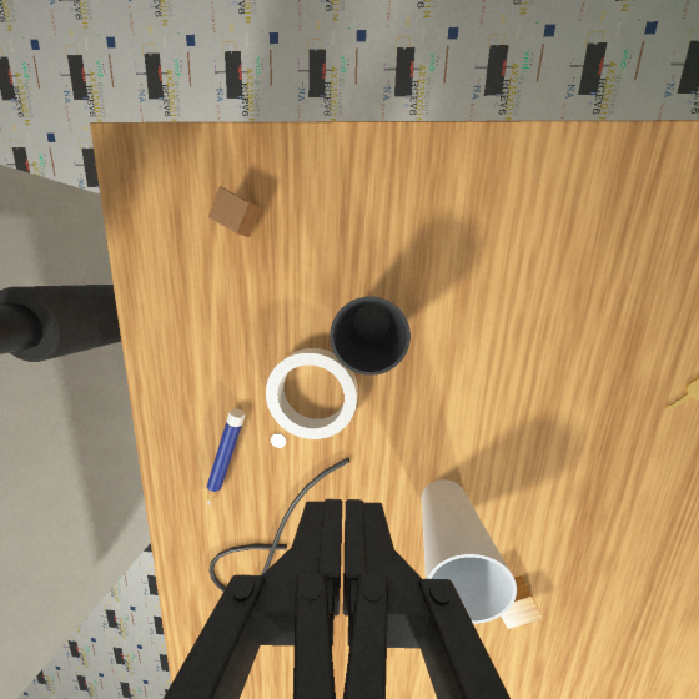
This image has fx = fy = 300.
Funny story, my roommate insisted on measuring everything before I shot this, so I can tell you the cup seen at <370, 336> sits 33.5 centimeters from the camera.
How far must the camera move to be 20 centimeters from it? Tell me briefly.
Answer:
It works out to 13.5 centimeters.
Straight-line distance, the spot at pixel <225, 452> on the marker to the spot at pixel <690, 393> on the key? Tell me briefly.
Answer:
Straight line: 52.6 centimeters.
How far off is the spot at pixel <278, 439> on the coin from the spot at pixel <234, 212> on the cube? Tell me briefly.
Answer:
Straight line: 26.3 centimeters.
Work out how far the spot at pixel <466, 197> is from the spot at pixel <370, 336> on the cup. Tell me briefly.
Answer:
Straight line: 16.9 centimeters.
